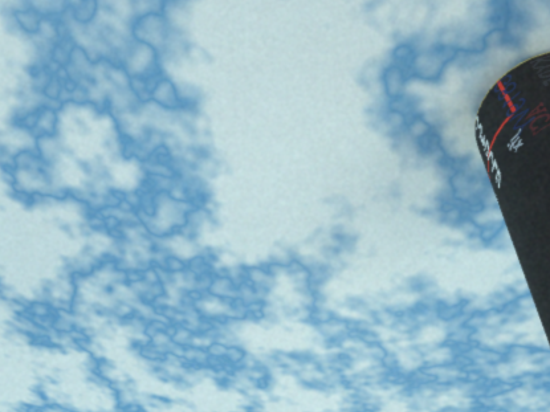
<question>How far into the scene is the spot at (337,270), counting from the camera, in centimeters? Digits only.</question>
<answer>25.3</answer>
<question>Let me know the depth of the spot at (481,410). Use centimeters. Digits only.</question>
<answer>30.7</answer>
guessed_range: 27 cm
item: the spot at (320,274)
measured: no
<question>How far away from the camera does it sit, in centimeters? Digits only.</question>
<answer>25.6</answer>
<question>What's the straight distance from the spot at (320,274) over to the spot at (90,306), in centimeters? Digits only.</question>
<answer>13.1</answer>
